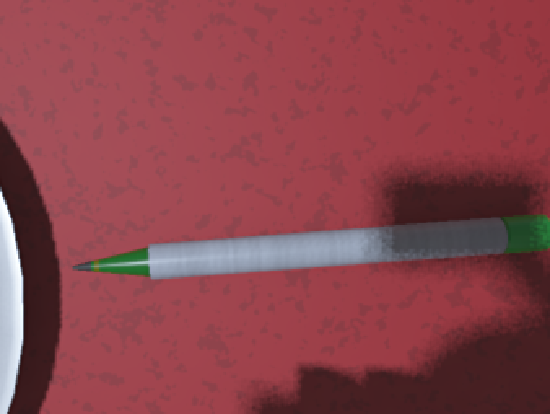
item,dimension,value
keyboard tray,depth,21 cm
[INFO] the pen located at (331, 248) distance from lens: 18 cm.
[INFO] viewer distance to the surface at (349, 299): 19 cm.
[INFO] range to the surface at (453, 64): 20 cm.
